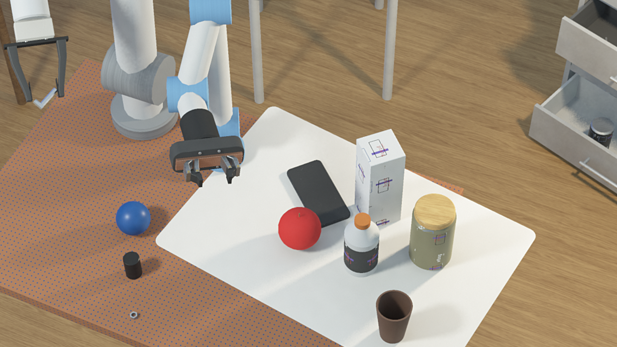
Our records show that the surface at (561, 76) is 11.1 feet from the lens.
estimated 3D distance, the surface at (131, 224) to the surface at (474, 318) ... 1.9 feet
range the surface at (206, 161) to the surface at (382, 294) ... 1.1 feet
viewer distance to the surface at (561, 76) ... 11.1 feet
